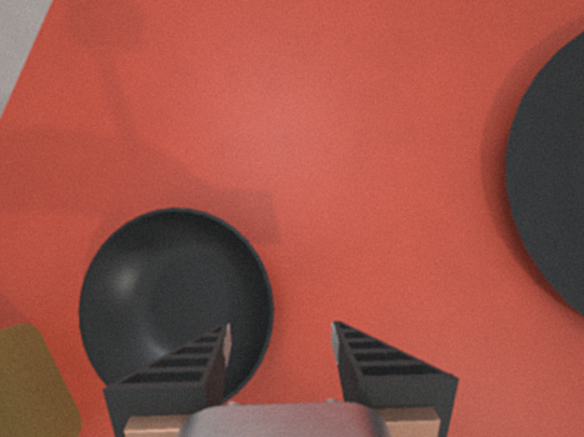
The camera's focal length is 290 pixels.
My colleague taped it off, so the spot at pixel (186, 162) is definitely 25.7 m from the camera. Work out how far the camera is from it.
I think there's been a mix-up: it looks like 25.7 cm, not 25.7 m.

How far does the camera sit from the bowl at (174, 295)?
About 24.5 cm.

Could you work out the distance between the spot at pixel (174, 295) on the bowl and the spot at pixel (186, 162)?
About 11.5 cm.

